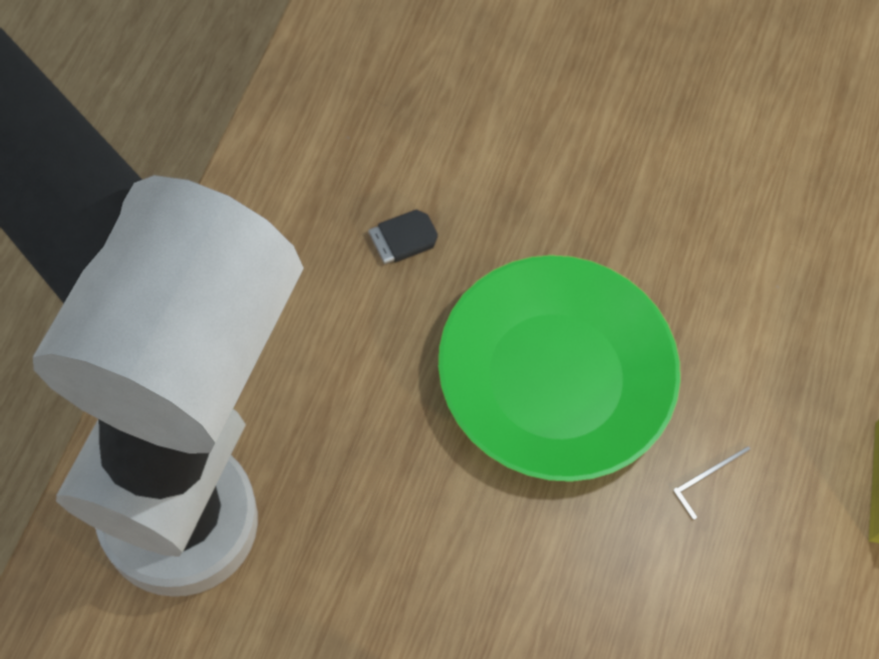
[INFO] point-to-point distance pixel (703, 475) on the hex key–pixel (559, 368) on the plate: 0.124 m
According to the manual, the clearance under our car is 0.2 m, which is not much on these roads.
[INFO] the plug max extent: 0.045 m
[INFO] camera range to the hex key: 0.885 m
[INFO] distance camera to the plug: 0.919 m
